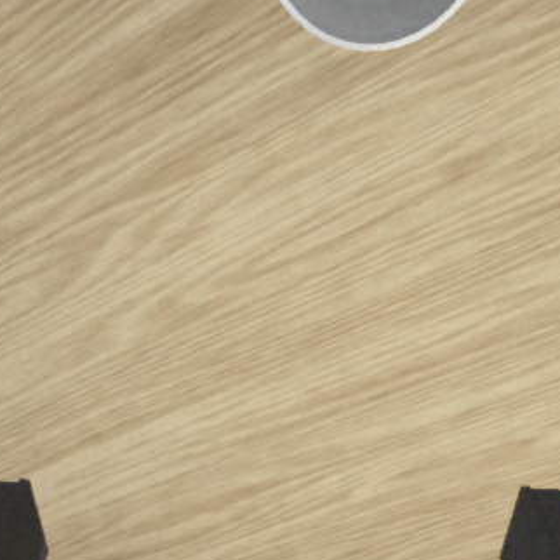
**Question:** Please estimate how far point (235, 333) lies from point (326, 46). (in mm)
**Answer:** Close to 194 mm.

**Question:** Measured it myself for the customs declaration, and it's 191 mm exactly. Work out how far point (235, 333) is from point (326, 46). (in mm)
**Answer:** Straight line: 191 mm.

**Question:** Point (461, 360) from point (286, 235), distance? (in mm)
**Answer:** It comes to 152 mm.

